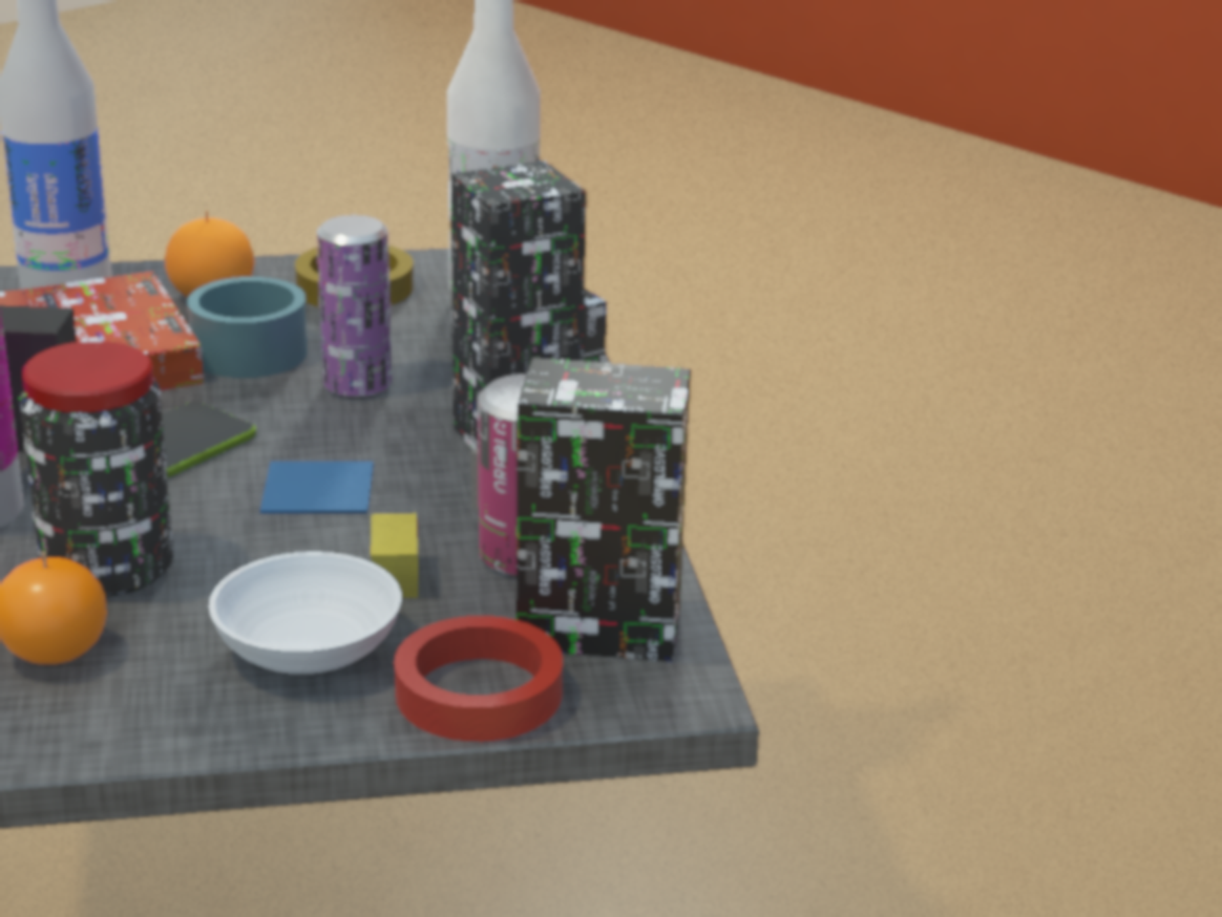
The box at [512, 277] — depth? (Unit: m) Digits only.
1.46
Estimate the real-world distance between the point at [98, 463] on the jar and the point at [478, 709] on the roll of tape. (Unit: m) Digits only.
0.29
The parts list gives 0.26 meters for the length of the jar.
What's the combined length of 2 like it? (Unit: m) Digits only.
0.52
